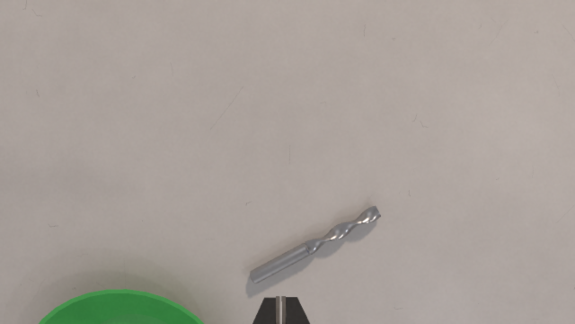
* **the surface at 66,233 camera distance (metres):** 0.252
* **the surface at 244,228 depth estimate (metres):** 0.255
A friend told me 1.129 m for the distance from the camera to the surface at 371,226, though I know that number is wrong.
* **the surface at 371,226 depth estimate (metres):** 0.258
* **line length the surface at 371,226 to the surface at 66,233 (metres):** 0.214
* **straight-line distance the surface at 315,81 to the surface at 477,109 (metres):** 0.11
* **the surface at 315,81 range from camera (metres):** 0.236
